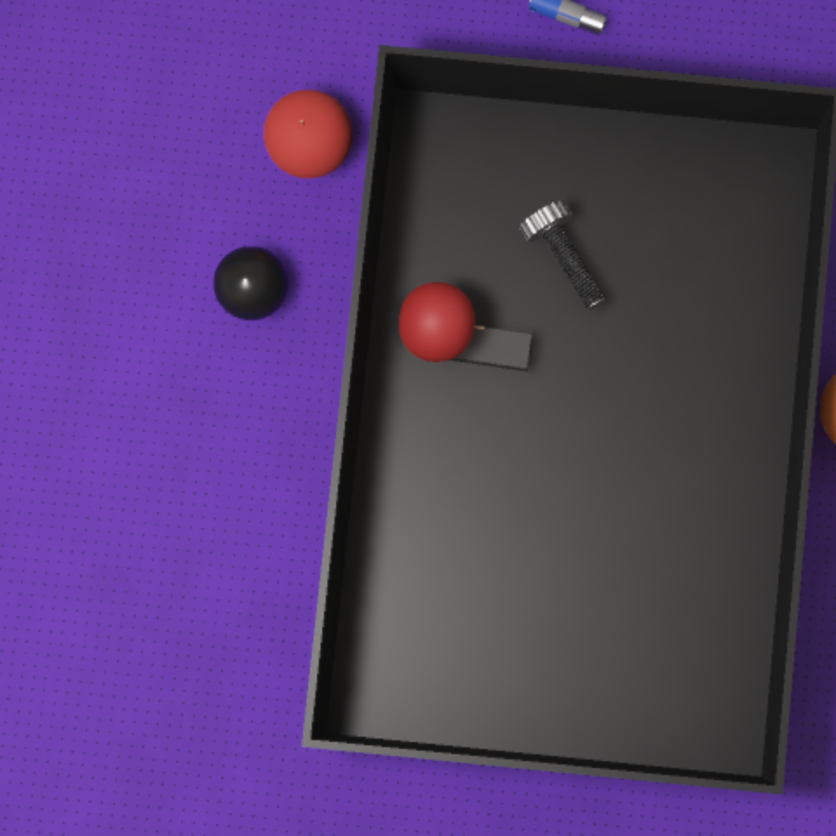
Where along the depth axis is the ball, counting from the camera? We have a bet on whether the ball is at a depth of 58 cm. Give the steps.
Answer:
Physical span ~ 6.3 cm
Opposite edges: (225, 309), (276, 258)
Apparent span = sqrt((276 - 225)**2 + (309 - 258)**2) = 72 px
Focal length ~ 2050 px
Distance = focal length * physical span / apparent span = 2050 * 6.3 / 72 = 179.4 cm
